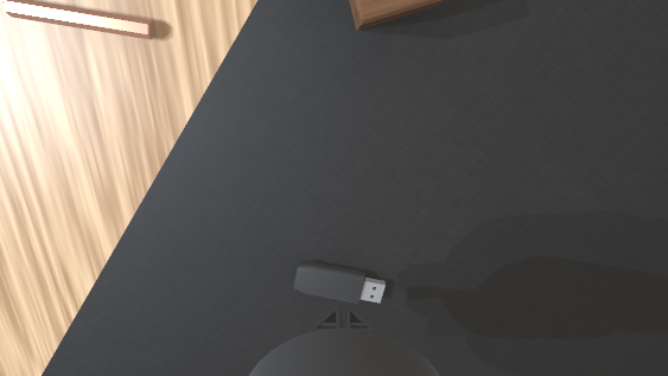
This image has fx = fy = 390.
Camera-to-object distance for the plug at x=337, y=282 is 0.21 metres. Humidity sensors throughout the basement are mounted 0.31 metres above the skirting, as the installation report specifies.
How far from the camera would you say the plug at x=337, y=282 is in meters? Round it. 0.21
